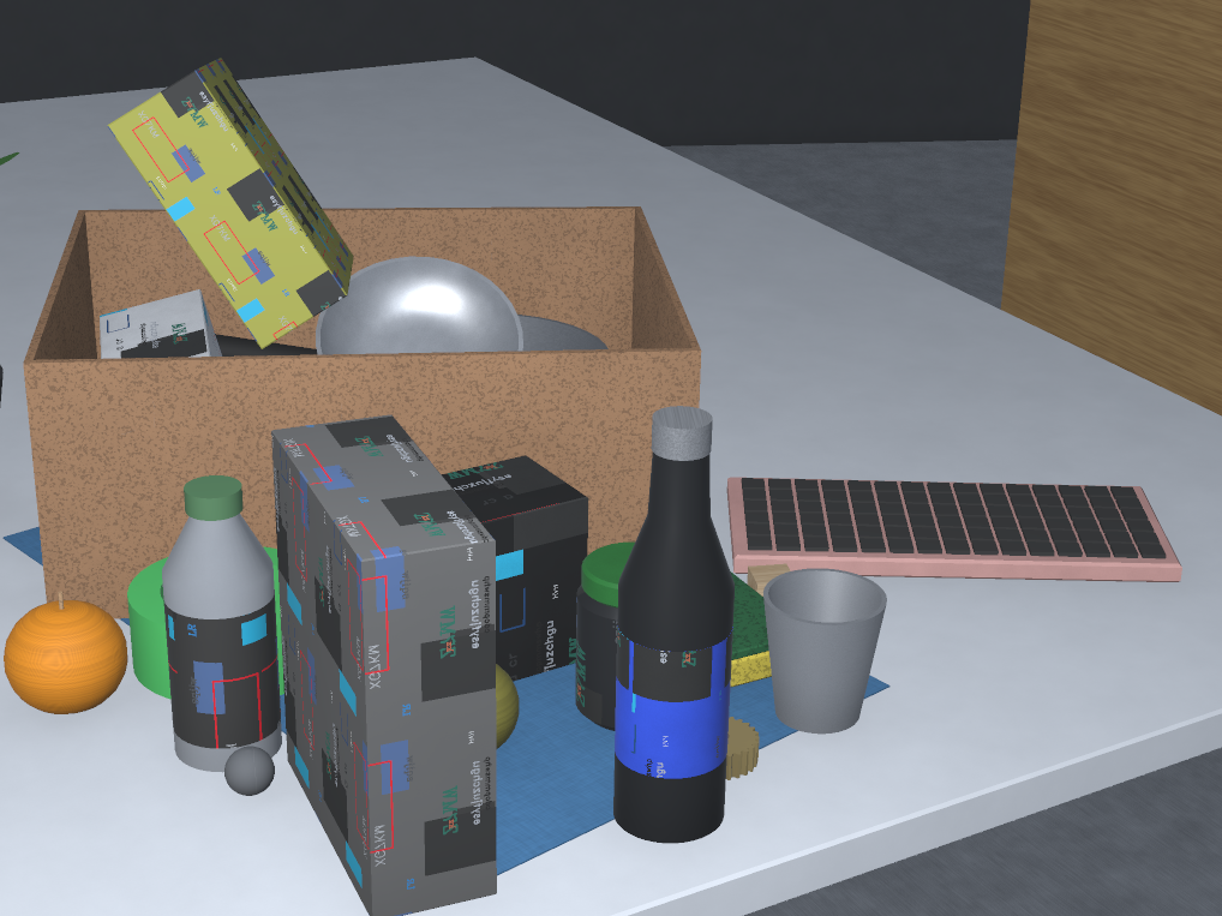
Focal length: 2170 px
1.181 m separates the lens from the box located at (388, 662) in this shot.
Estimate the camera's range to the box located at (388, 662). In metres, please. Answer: 1.181 m
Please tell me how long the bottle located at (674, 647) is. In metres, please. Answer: 0.276 m
